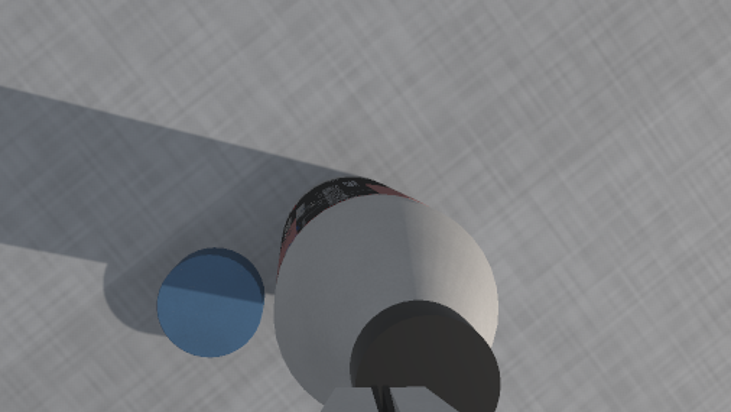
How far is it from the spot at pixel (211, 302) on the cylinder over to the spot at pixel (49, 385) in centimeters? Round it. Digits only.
9
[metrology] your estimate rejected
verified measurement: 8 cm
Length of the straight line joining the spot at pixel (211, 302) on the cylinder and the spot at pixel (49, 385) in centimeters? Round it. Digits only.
8
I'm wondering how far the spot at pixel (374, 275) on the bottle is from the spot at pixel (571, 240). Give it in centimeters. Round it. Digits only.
18
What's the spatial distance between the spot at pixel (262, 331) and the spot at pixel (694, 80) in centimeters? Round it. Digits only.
21
